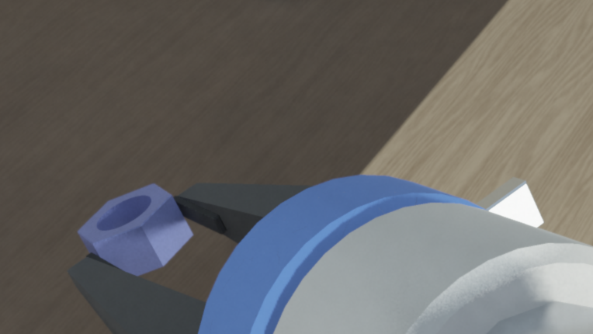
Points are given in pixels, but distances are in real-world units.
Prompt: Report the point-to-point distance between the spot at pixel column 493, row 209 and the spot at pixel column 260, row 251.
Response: 0.067 metres.

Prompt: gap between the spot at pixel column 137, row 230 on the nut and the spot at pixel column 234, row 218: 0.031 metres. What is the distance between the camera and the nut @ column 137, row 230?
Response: 0.49 metres.

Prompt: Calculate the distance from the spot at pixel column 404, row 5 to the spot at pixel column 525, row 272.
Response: 2.262 metres.

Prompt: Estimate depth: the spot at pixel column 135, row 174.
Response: 2.193 metres.

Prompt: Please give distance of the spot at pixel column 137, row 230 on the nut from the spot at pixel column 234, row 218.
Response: 0.031 metres.

